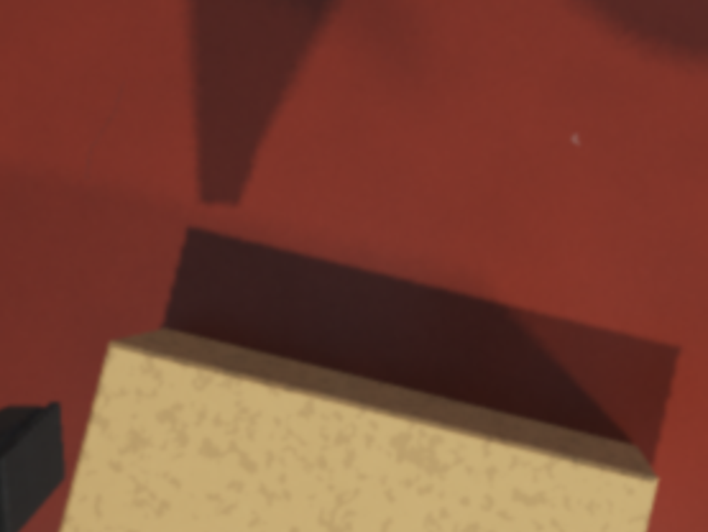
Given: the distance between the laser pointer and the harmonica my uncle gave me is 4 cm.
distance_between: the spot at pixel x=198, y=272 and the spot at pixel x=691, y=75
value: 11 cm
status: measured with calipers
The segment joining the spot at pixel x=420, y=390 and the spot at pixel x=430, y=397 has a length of 0.5 cm.
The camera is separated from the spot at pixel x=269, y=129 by 23 cm.
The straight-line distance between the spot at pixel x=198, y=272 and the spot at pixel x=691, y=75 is 11 cm.
